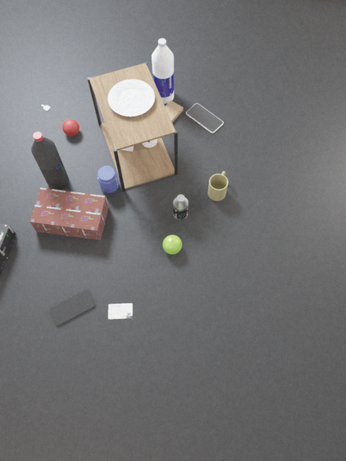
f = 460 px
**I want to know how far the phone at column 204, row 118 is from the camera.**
I'd estimate 2 m.

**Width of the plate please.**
Roughly 0.17 m.

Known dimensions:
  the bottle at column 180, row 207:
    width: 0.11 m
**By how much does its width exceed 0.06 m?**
Going by the figure you gave, it's 0.05 m.

